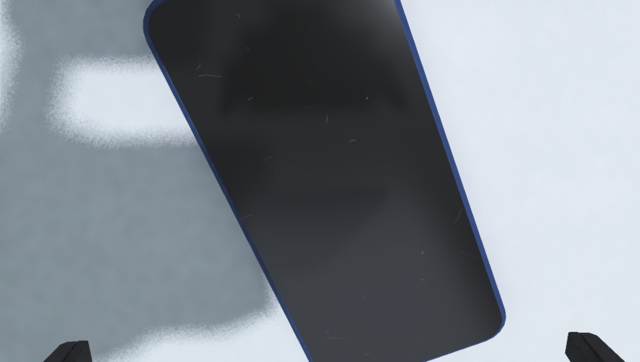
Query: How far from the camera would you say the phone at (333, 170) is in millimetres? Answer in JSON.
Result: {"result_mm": 173}
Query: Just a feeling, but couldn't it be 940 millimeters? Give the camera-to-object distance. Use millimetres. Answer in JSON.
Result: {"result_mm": 173}
